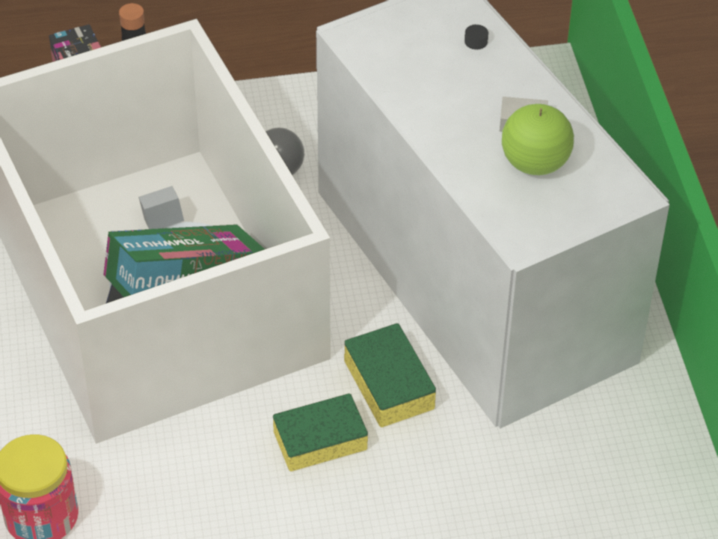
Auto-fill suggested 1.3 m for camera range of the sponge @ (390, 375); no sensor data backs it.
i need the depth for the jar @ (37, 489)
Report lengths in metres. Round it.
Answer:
roughly 2.1 m
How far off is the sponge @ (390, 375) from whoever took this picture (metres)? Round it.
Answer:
roughly 2.3 m
